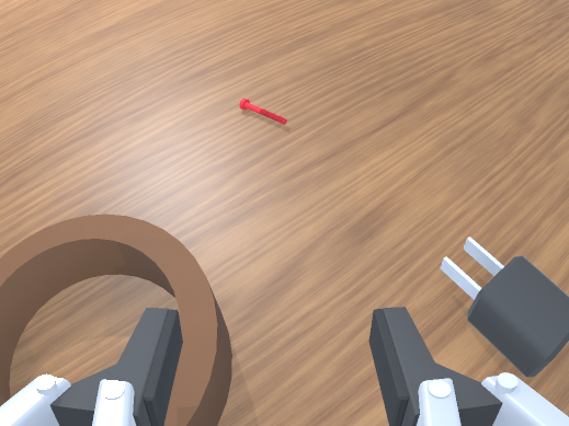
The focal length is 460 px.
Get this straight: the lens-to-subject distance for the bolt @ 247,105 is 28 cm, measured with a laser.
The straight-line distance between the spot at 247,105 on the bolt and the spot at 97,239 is 13.2 cm.
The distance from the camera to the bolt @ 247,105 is 28 cm.
